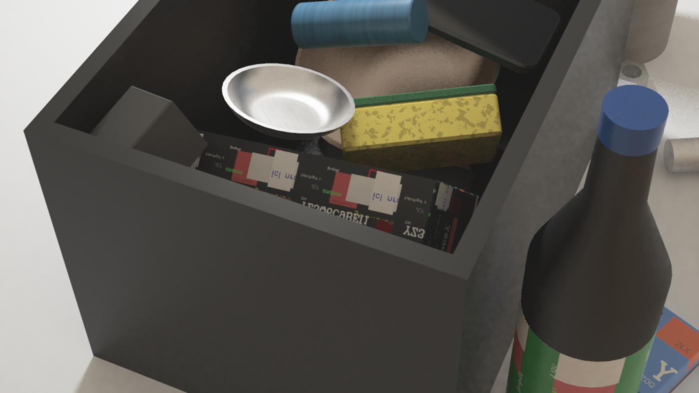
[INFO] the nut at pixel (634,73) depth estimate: 990 mm
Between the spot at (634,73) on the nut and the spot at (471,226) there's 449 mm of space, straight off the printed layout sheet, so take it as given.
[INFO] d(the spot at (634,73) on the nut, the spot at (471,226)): 449 mm
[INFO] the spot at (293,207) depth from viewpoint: 616 mm
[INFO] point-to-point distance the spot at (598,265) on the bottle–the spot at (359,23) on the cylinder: 278 mm
